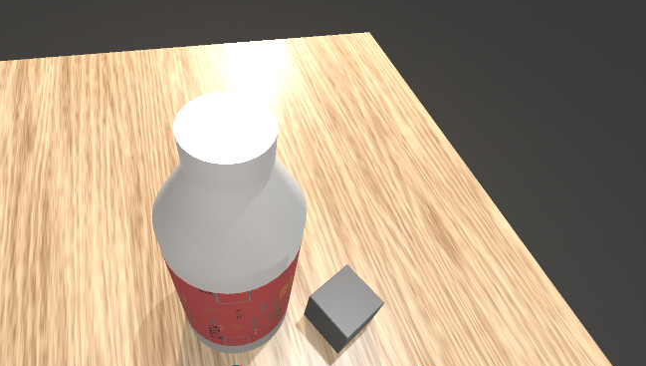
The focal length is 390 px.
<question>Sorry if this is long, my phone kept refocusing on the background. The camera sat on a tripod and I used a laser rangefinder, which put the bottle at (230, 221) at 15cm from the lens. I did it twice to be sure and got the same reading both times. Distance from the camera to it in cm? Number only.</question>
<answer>15</answer>
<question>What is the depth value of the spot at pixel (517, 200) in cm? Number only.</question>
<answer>171</answer>
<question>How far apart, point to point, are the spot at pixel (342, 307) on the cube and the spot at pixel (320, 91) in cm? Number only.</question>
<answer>25.8</answer>
